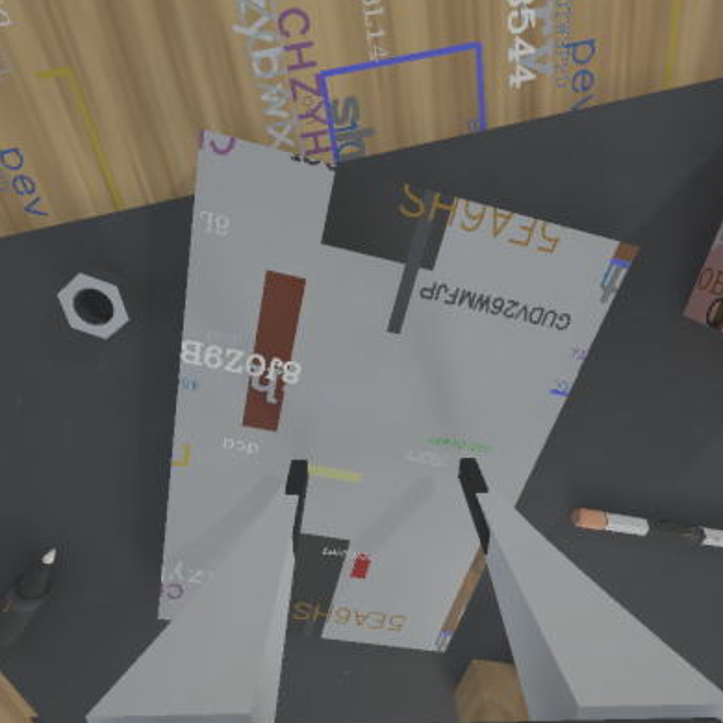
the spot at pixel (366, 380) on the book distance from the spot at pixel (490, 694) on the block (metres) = 0.189
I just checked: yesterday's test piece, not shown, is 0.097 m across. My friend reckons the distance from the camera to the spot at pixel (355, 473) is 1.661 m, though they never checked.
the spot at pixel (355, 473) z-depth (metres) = 0.173
